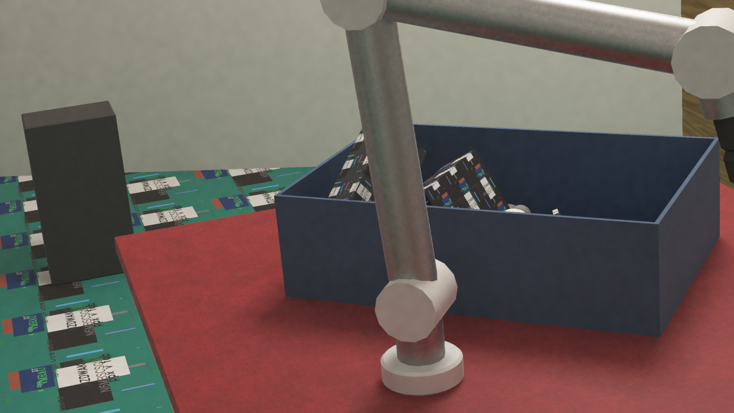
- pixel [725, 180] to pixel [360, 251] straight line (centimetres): 175
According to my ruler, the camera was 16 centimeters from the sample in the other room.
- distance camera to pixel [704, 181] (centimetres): 215
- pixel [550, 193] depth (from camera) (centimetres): 238
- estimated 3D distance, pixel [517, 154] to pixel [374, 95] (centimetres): 70
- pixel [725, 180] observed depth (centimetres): 359
